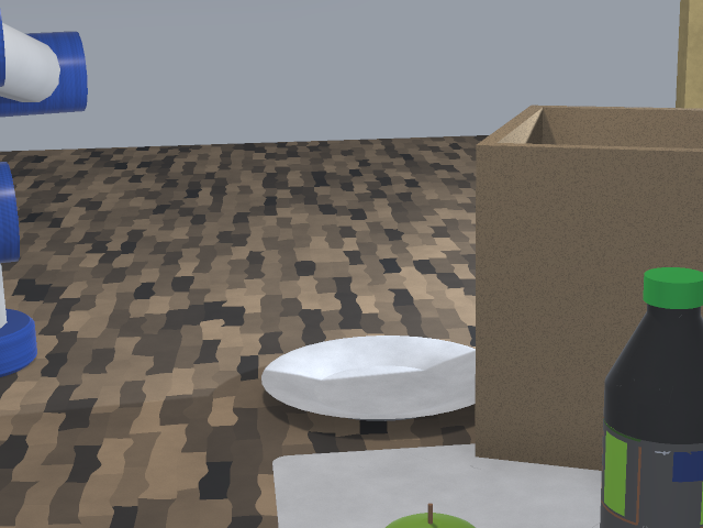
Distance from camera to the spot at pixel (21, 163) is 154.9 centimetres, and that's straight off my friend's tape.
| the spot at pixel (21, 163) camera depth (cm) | 154.9 |
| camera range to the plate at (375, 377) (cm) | 75.1 |
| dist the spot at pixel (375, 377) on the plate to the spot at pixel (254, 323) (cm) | 15.1 |
